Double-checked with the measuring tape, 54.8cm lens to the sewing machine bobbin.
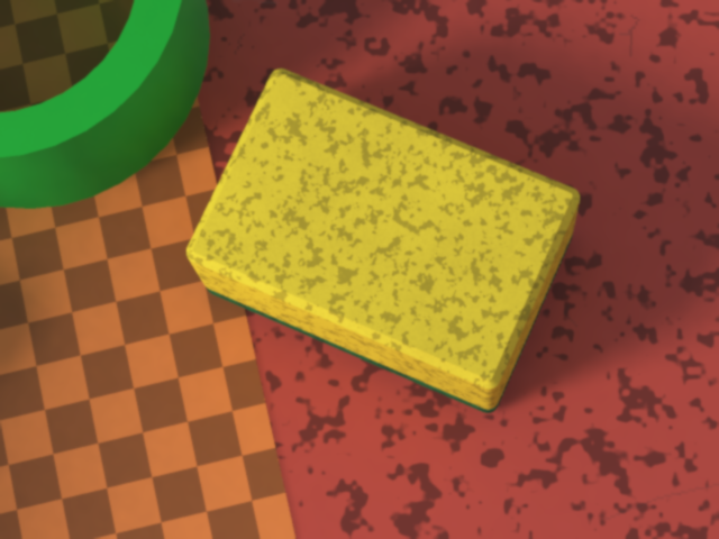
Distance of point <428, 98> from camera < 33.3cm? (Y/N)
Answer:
N
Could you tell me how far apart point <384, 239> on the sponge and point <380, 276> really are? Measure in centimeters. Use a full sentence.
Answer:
Taking depth into account, point <384, 239> on the sponge and point <380, 276> are 1cm apart.
